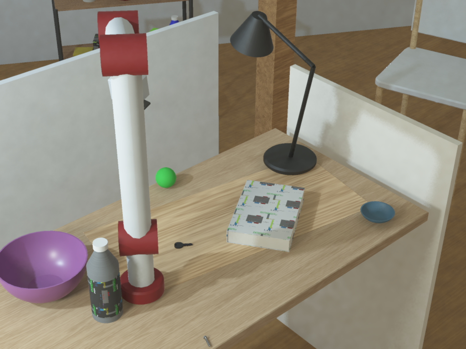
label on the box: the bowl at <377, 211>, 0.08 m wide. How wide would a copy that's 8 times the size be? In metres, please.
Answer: 0.64 m.
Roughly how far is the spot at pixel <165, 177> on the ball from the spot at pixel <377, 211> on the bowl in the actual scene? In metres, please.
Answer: 0.53 m.
